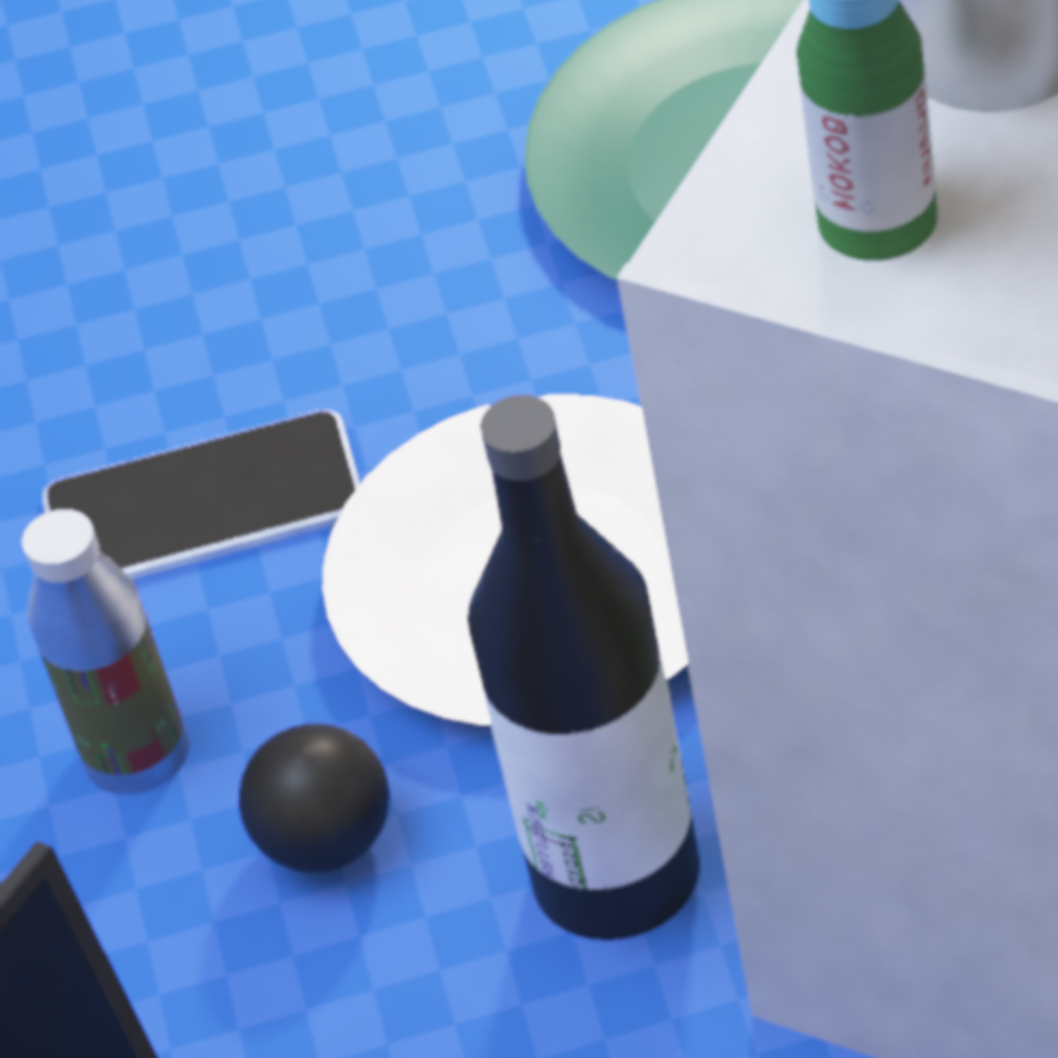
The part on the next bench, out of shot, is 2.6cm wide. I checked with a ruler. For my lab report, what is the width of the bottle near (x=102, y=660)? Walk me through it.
Depth: about 172.6 cm
Edge pixels: (46, 671), (149, 632)
Size in the image = sqrt((149 - 46)^2 + (671 - 632)^2) = 110 px
Focal length: about 3910 px
Physical size = depth * size in the image / focal length = 172.6 * 110 / 3910 = 4.9 cm
